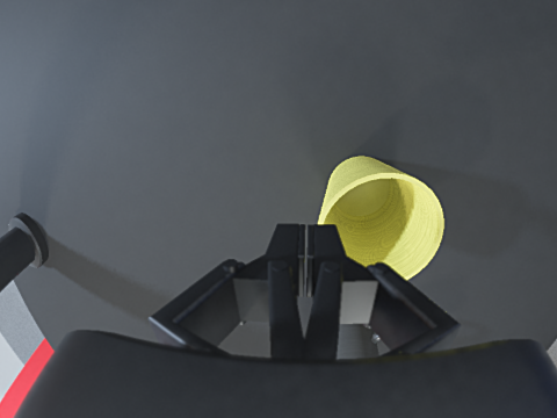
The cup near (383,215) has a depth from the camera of 237 mm.
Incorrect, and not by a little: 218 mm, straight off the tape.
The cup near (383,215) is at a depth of 218 mm.
